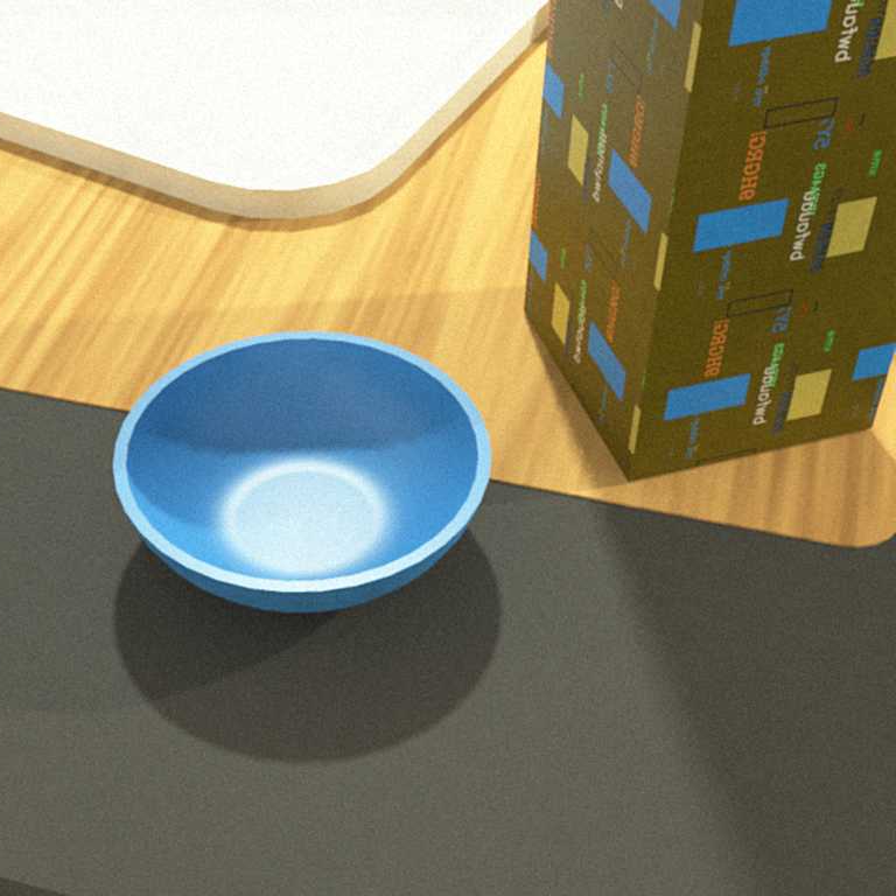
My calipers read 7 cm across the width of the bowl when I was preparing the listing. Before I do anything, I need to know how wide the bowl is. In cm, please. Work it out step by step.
Real size = 7.0 cm, as given
Answer: 7.0 cm
